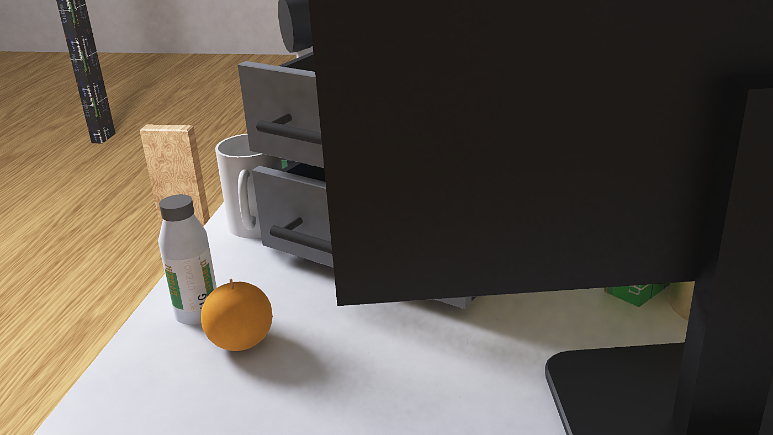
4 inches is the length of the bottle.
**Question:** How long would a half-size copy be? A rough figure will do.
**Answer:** 2 inches.

